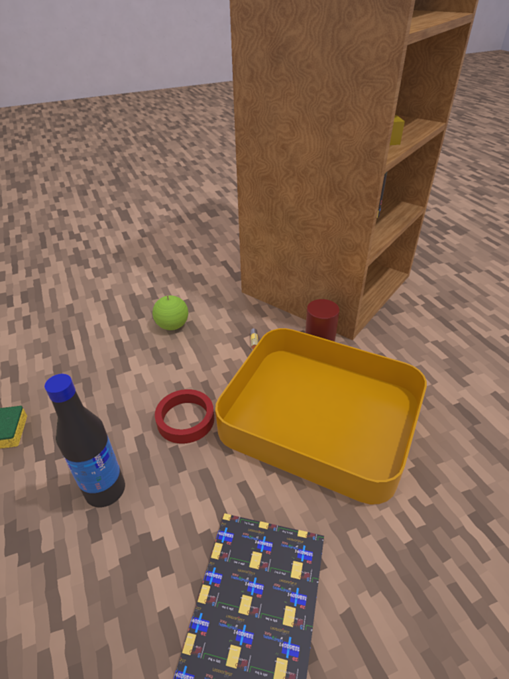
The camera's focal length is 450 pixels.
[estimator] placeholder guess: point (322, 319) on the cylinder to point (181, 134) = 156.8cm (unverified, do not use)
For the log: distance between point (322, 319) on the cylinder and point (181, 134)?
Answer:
147cm
